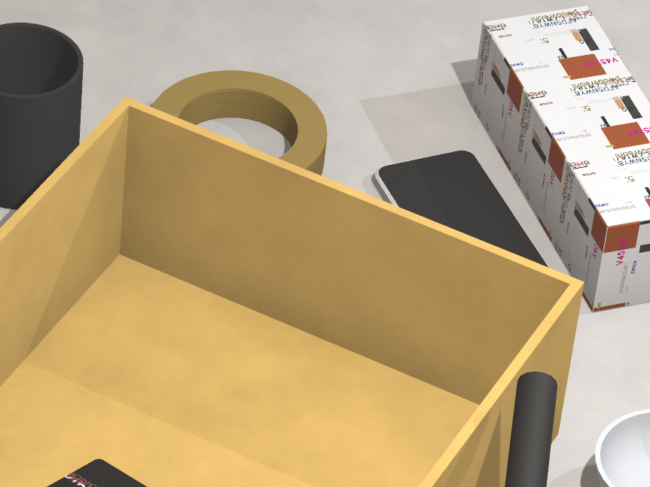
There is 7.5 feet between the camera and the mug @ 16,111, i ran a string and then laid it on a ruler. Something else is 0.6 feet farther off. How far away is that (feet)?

8.1

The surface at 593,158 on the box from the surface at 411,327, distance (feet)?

0.6

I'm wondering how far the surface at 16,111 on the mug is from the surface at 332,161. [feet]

0.7

